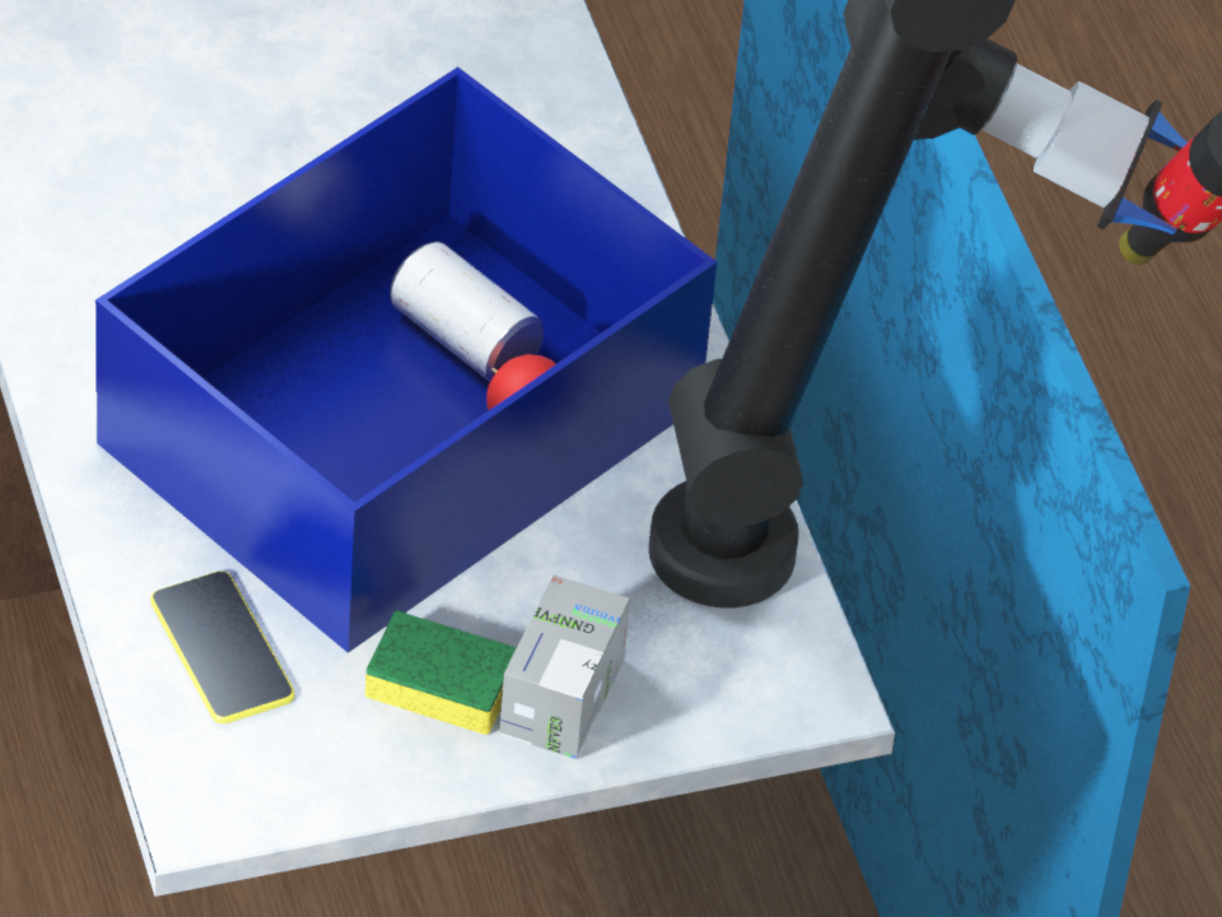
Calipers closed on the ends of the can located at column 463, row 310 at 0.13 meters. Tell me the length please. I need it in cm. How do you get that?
Real size = 13.0 cm (as stated)
Answer: 13.0 cm
